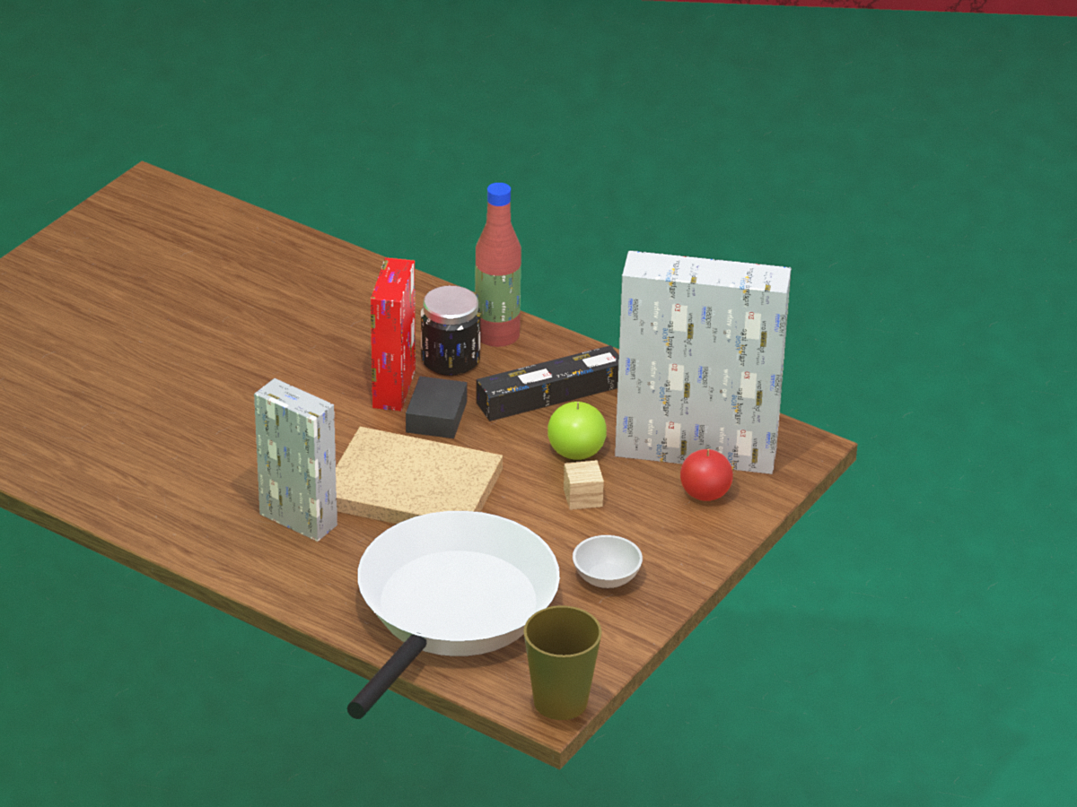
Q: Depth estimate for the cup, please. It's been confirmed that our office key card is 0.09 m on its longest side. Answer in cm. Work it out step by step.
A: True size ≈ 12.7 cm
Edges: (559, 606), (574, 716)
Size in pixels = √((574 - 559)² + (716 - 606)²) = 111 px
Focal length ≈ 3090 px
Distance = focal length · true size / size in pixels = 3090 · 12.7 / 111 = 353.5 cm
